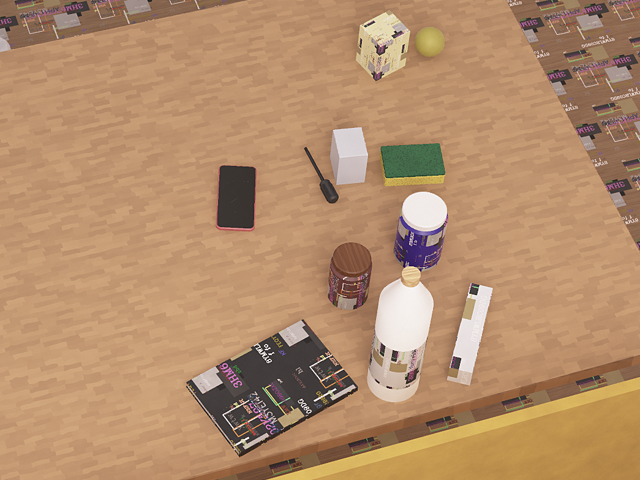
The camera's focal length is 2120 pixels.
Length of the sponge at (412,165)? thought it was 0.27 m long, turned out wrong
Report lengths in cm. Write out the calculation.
Distance ~ 383.9 cm
Edge pixels: (381, 166), (442, 163)
Apparent size = sqrt((442 - 381)**2 + (166 - 163)**2) = 61 px
Actual size = distance * apparent size / focal length = 383.9 * 61 / 2120 = 11.0 cm
